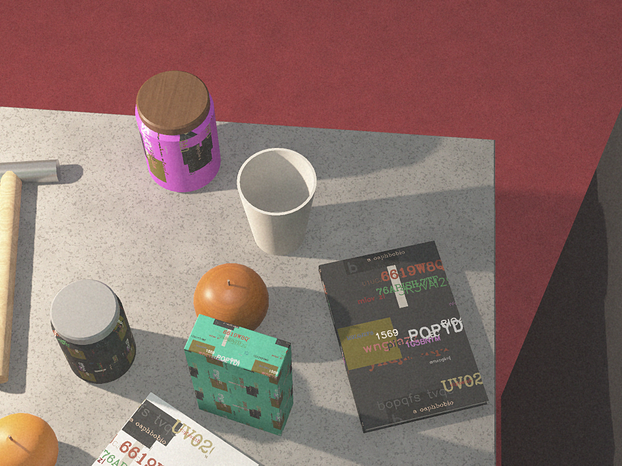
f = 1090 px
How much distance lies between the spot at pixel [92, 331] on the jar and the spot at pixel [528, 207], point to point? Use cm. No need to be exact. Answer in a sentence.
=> The distance from the spot at pixel [92, 331] on the jar to the spot at pixel [528, 207] is 141 centimeters.
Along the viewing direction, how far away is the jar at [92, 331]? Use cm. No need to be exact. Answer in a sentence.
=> The jar at [92, 331] has a depth from the camera of 109 centimeters.
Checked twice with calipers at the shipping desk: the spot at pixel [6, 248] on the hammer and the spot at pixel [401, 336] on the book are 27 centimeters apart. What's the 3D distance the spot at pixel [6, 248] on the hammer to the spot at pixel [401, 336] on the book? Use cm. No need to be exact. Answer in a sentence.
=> Measured in 3D, the distance from the spot at pixel [6, 248] on the hammer to the spot at pixel [401, 336] on the book is 27 centimeters.
